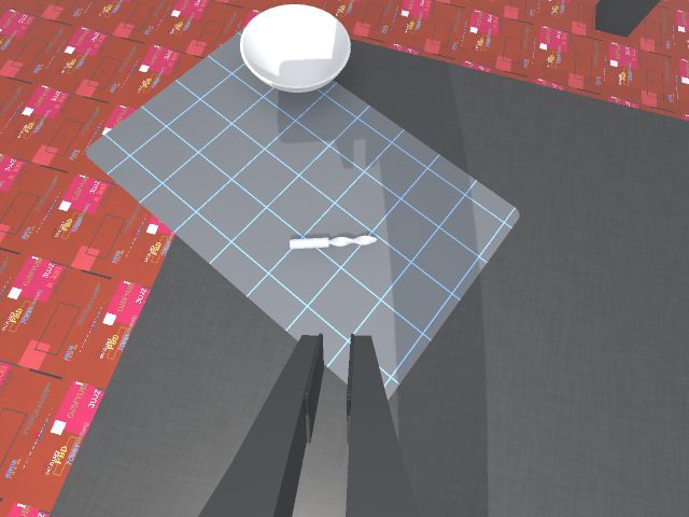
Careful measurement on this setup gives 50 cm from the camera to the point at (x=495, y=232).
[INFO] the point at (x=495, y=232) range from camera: 50 cm
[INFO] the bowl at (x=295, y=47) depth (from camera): 58 cm
